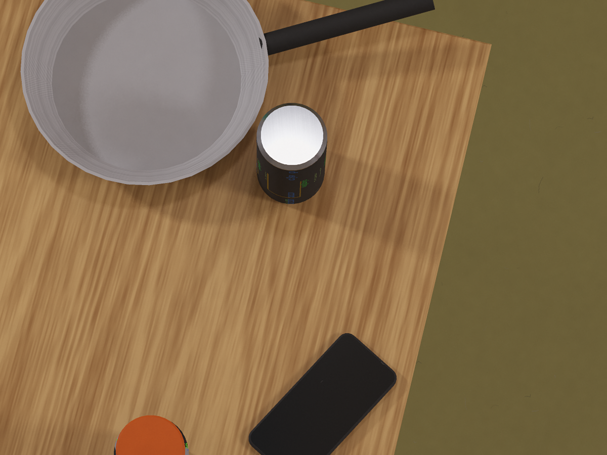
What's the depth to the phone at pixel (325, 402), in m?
2.45
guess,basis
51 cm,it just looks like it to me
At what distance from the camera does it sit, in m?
2.45
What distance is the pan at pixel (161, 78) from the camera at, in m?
2.54
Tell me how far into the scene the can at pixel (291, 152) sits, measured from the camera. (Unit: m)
2.39
